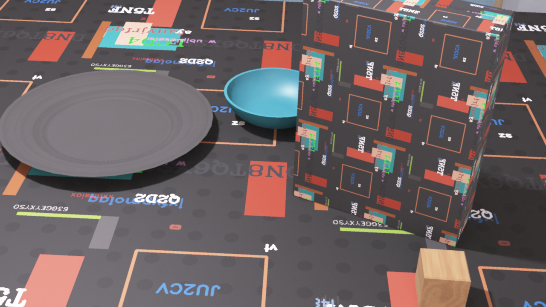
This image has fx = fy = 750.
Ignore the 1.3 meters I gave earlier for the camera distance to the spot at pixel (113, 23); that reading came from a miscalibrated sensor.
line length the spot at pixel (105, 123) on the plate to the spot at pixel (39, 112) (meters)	0.074
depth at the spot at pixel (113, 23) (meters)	1.06
